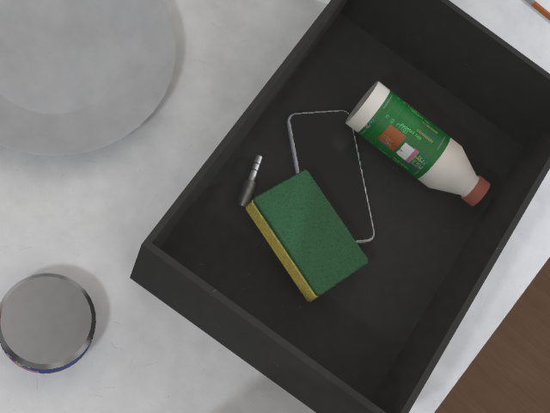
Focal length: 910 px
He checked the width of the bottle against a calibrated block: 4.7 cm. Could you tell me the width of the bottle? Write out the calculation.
Real size ≈ 4.7 cm (from the question)
Answer: 4.7 cm
